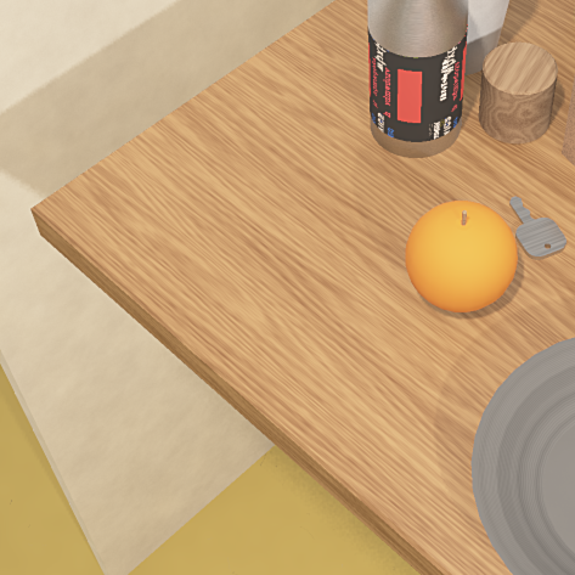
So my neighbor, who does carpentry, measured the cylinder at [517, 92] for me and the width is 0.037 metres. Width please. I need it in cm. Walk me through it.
Physical span = 3.7 cm (given)
Answer: 3.7 cm
